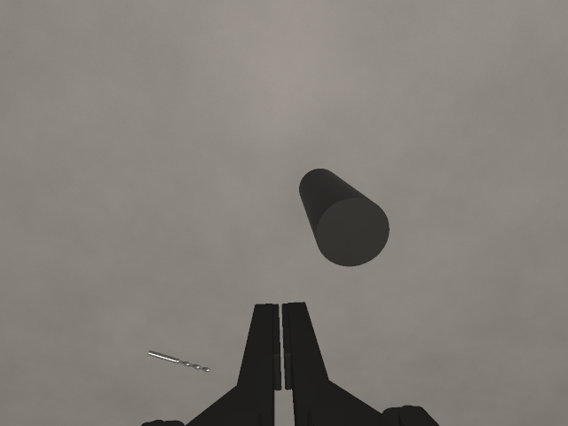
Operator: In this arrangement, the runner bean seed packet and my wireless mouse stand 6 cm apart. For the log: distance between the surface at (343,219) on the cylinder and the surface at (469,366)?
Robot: 21.9 cm
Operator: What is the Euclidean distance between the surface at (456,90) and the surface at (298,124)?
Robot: 9.3 cm
